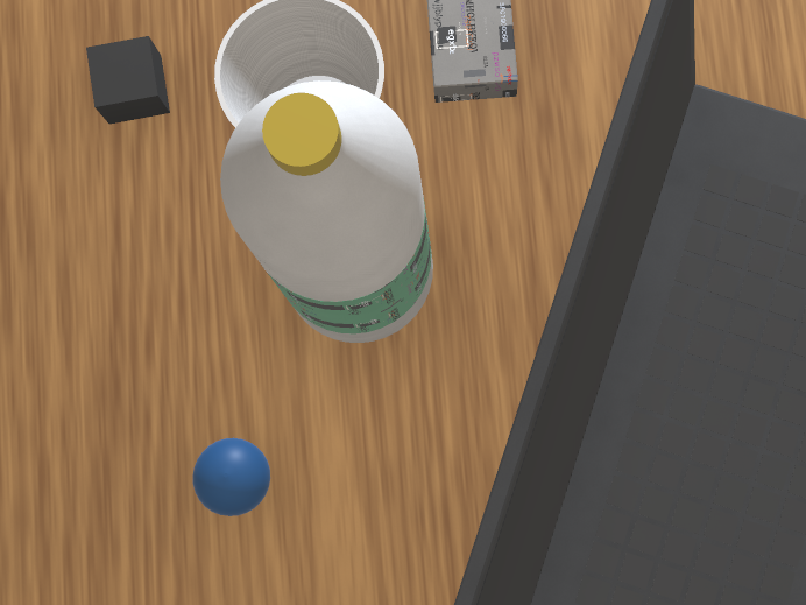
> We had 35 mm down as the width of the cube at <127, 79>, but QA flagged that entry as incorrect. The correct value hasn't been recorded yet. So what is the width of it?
Around 42 mm
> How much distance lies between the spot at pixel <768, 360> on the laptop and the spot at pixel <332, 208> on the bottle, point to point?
Around 344 mm
